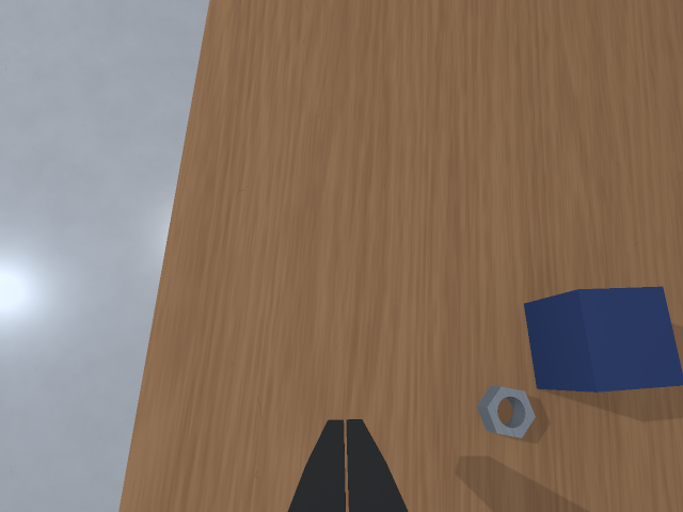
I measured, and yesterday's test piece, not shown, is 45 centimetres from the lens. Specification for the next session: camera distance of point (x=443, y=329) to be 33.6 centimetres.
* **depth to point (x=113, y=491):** 73.7 centimetres
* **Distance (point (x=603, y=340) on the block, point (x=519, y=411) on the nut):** 4.8 centimetres
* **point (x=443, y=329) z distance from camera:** 21 centimetres
